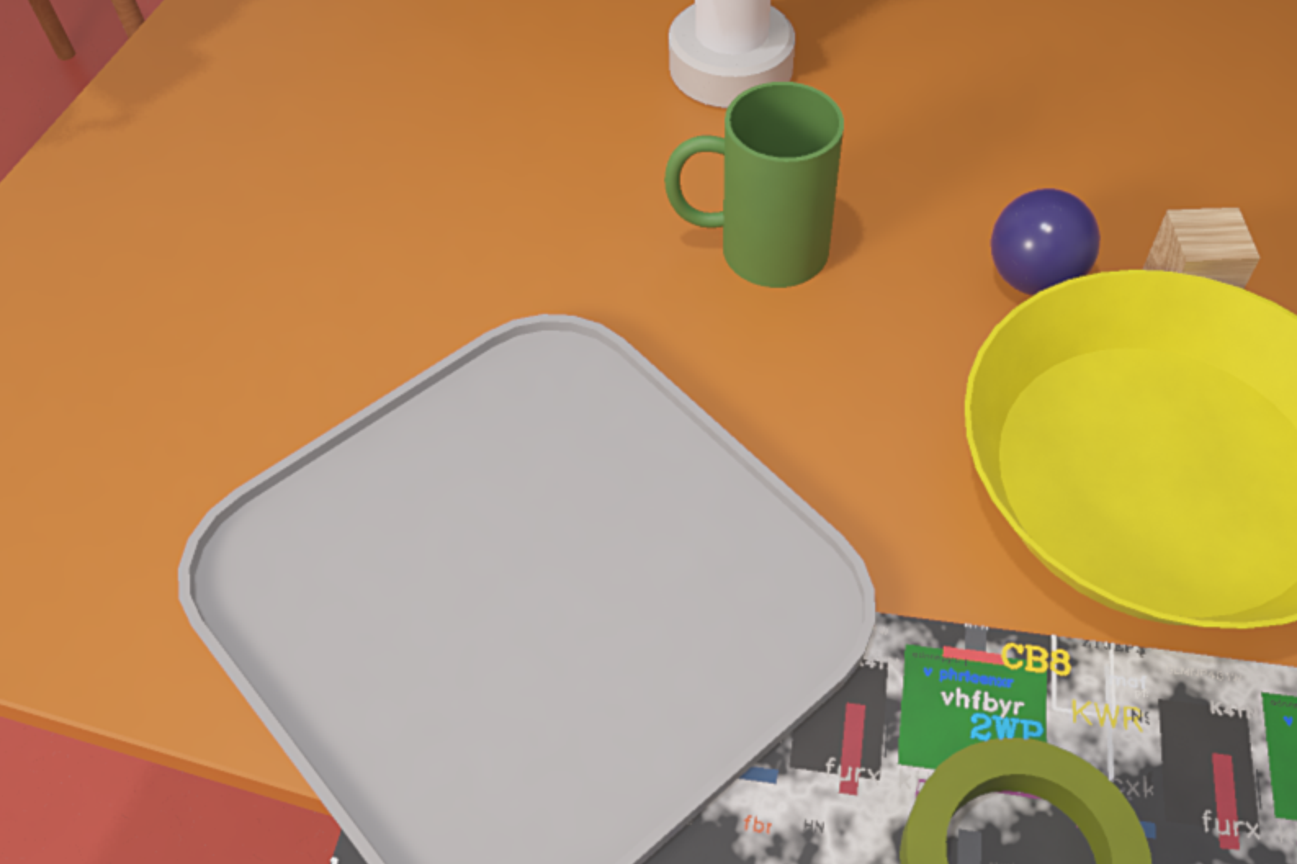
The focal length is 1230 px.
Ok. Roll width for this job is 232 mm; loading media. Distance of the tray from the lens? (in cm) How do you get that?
True size ≈ 28.8 cm
Edge pixels: (305, 779), (747, 452)
Size in pixels = sqrt((747 - 305)^2 + (779 - 452)^2) = 550 px
Distance from the camera = focal length * true size / size in pixels = 1230 * 28.8 / 550 = 64.4 cm
